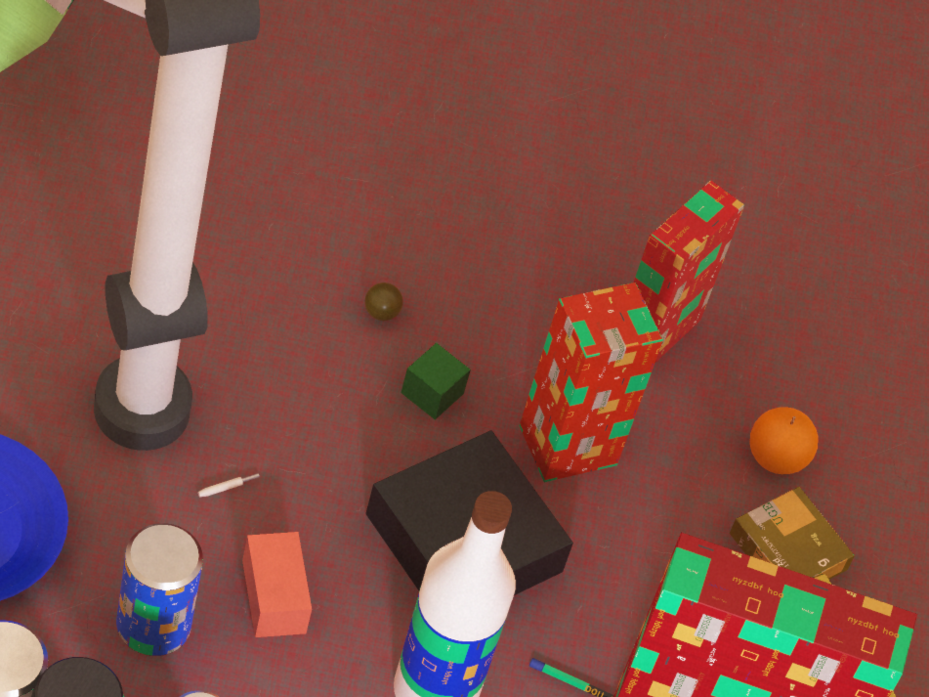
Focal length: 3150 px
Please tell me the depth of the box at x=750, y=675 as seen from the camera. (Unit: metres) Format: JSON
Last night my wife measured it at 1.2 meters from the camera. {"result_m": 1.2}
